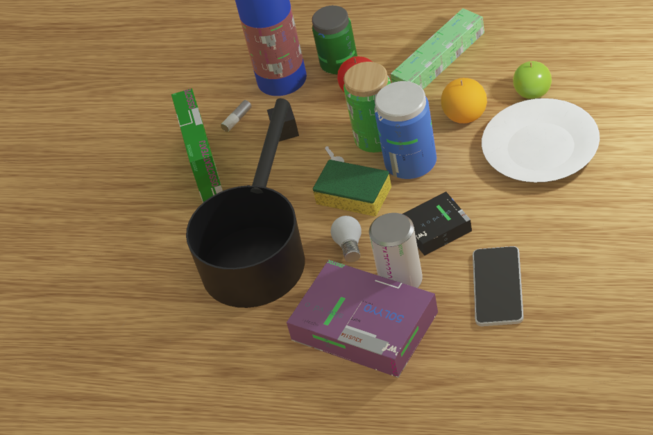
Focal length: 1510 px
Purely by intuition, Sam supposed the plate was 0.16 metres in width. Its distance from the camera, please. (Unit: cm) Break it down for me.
Actual size ~ 18.6 cm
Edge pixels: (482, 140), (599, 140)
Size in pixels = 599 - 482 = 117 px
Distance from the camera = focal length * actual size / size in pixels = 1510 * 18.6 / 117 = 240.1 cm
